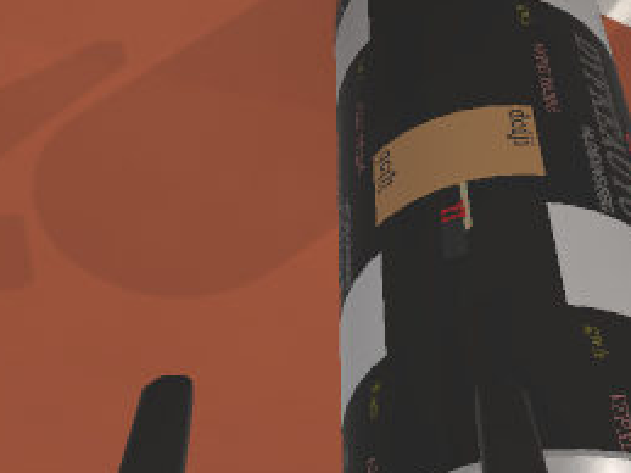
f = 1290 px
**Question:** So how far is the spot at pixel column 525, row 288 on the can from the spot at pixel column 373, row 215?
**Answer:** ~34 mm

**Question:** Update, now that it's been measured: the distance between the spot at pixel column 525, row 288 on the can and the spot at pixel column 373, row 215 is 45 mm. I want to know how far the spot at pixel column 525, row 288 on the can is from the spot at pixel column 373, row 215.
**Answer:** 45 mm

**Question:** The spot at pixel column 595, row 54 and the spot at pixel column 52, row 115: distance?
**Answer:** ~167 mm

